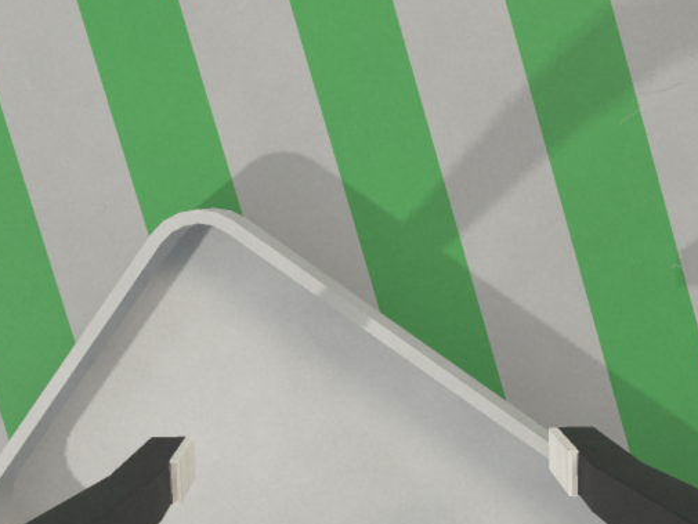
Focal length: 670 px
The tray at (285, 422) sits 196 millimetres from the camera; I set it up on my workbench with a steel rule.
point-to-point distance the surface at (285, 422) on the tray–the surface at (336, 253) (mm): 51
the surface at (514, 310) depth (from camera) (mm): 196
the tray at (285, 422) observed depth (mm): 196
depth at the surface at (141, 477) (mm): 129
